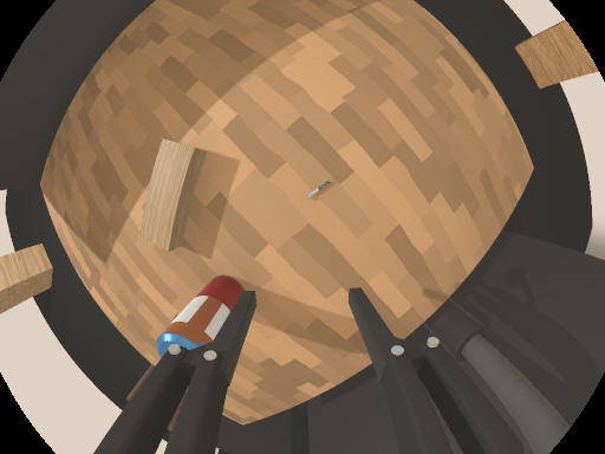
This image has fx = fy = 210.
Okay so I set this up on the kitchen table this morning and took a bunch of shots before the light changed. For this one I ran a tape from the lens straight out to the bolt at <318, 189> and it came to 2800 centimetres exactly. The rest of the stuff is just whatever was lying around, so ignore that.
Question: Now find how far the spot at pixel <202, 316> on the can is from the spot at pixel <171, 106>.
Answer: 26.4 centimetres

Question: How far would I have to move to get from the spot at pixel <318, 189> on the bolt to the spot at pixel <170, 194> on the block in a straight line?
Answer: 16.9 centimetres

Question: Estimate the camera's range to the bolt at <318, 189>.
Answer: That 2800 centimetres doesn't fit this picture. I'd estimate 23 centimetres.

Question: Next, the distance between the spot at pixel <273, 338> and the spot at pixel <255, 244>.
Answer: 14.2 centimetres

